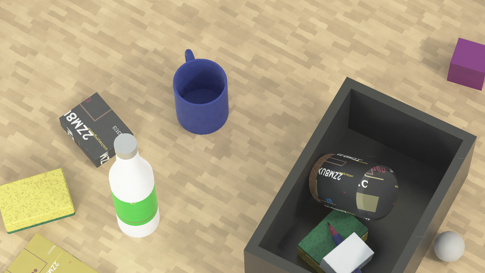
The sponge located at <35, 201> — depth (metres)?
about 2.28 meters
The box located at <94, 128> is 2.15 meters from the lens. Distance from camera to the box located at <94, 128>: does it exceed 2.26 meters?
no
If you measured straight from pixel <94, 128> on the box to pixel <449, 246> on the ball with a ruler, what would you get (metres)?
about 0.49 meters
